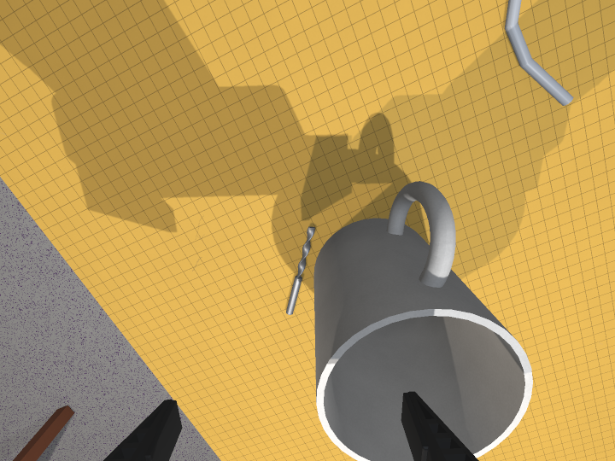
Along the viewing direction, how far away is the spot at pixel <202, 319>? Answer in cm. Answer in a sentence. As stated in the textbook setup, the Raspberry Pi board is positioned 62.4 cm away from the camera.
The depth is 25cm.
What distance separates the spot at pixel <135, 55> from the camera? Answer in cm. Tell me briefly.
18.8cm, roughly.
